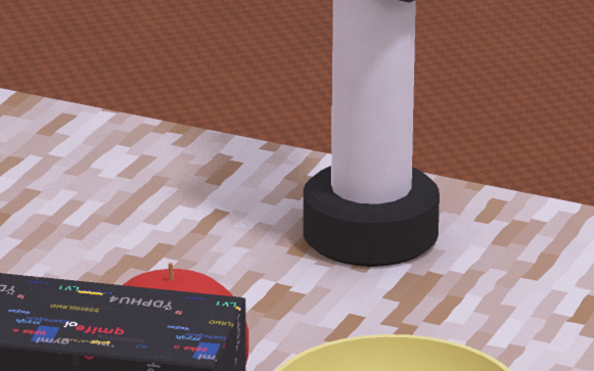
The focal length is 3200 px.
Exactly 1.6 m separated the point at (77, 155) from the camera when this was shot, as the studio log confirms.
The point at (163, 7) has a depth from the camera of 3.15 m.
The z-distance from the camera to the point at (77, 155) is 1.6 m.
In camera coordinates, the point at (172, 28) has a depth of 3.11 m.
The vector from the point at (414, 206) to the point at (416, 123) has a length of 1.43 m.
